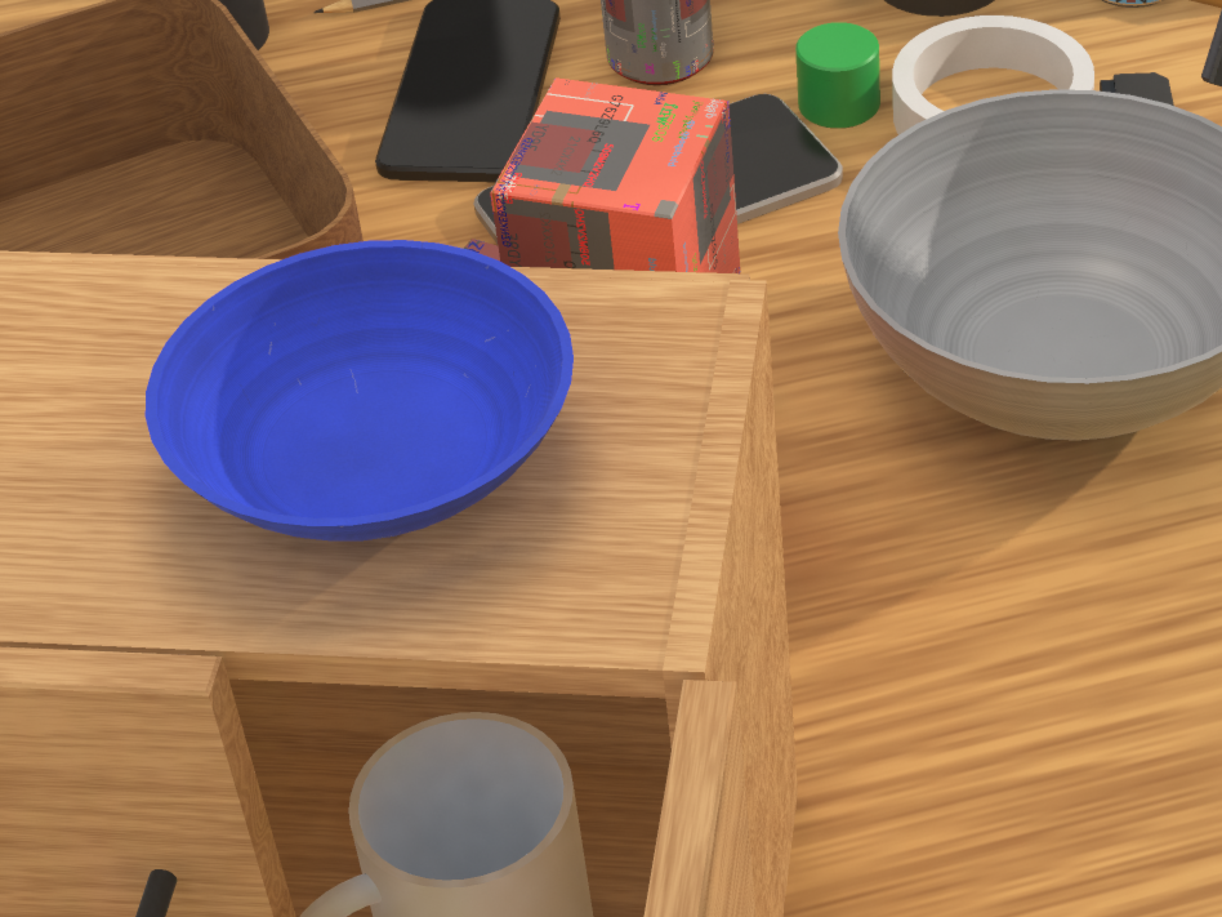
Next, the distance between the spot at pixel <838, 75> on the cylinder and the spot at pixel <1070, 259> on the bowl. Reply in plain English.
0.154 meters

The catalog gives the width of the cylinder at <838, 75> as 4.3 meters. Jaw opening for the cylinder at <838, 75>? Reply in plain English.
About 0.038 meters, going by the photo. Is 4.3 meters a typo?

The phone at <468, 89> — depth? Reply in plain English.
It's roughly 1.279 meters from the lens.

